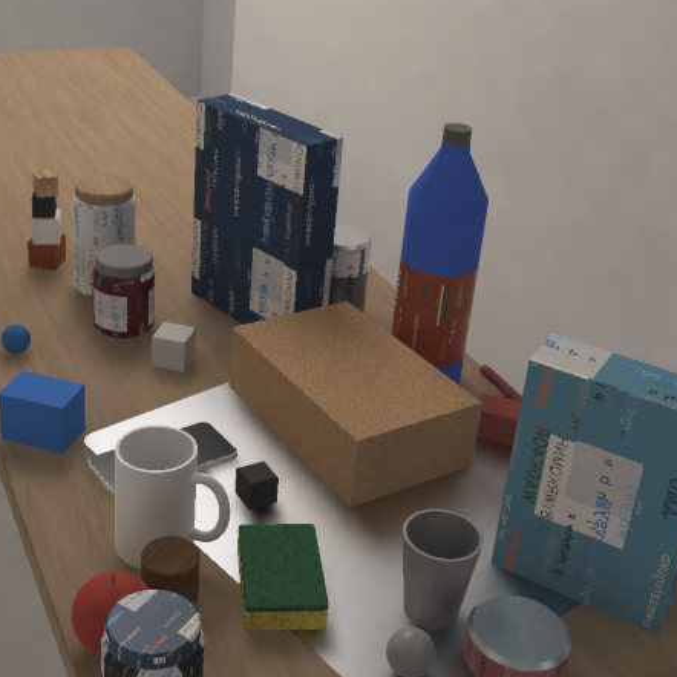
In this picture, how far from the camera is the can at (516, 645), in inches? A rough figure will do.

35in

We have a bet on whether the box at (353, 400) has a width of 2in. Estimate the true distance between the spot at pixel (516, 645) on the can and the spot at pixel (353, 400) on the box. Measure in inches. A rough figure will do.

12in

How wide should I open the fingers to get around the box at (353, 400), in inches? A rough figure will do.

7in

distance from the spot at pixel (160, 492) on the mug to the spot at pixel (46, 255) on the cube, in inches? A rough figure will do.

25in

